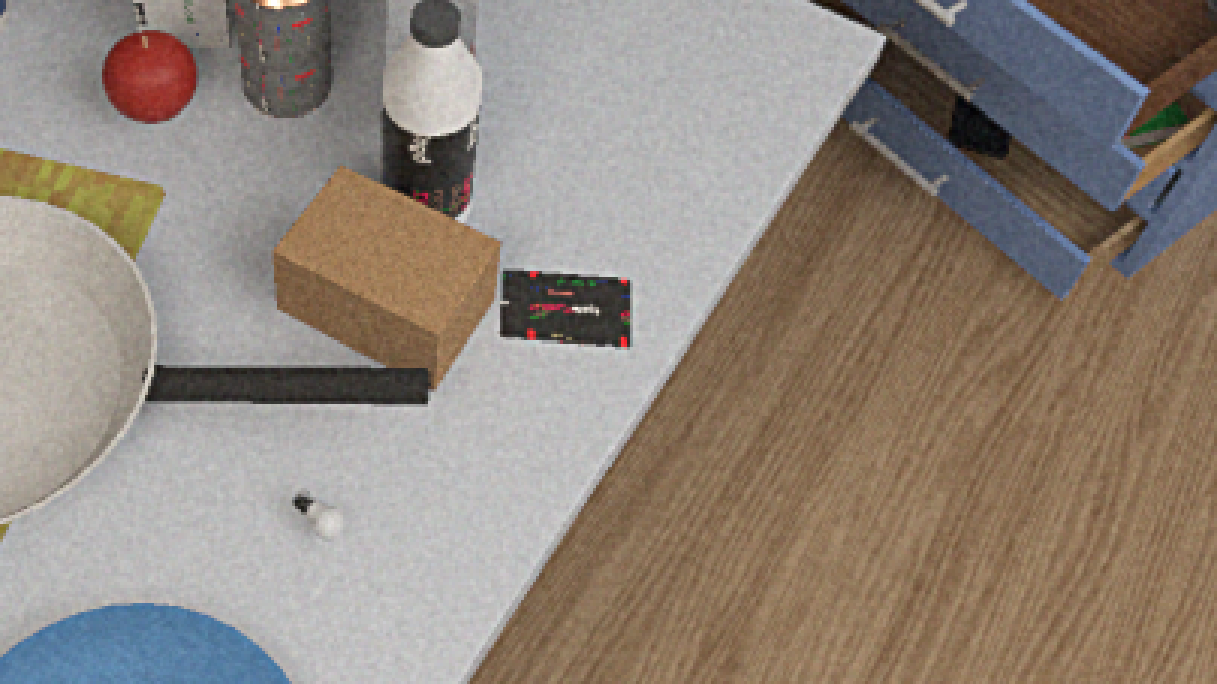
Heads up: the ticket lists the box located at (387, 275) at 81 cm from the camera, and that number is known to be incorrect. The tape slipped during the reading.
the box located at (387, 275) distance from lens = 93 cm
